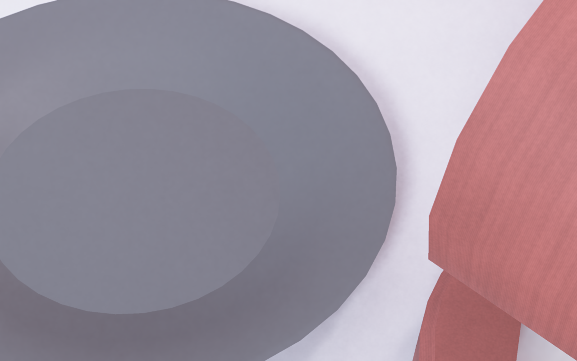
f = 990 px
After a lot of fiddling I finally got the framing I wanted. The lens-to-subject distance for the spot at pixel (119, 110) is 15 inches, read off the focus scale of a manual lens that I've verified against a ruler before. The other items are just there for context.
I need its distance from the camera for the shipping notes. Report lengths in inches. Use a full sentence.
The spot at pixel (119, 110) has a depth from the camera of 15 inches.
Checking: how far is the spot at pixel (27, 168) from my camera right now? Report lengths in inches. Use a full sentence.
Measured from the camera, the spot at pixel (27, 168) is 14.2 inches away.
